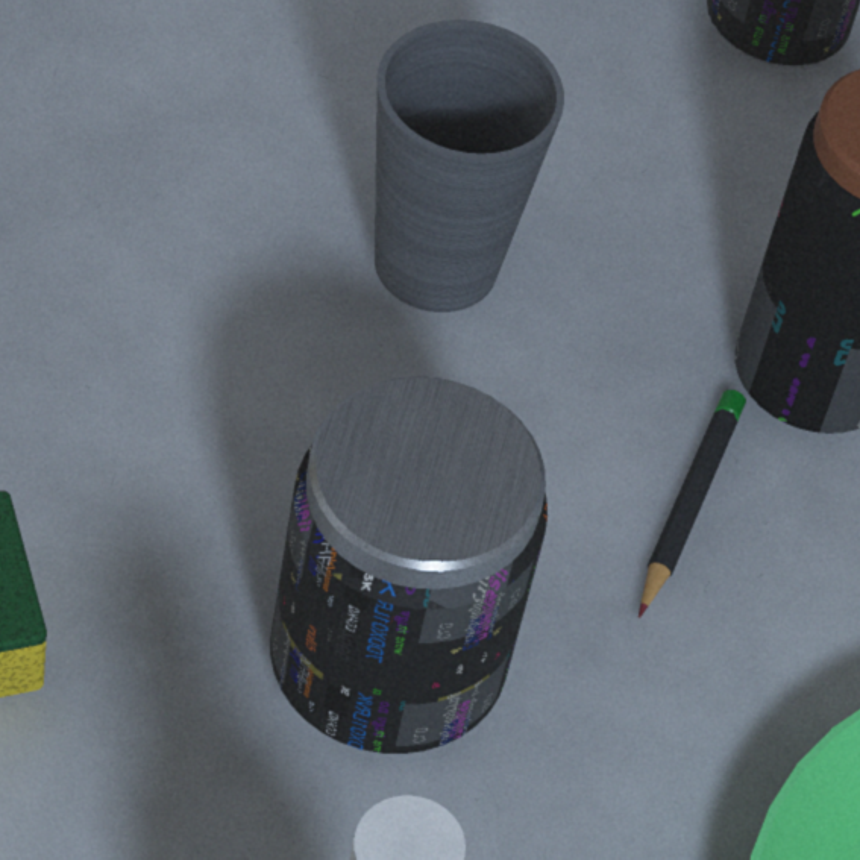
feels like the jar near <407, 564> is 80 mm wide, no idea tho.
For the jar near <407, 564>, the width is 84 mm.
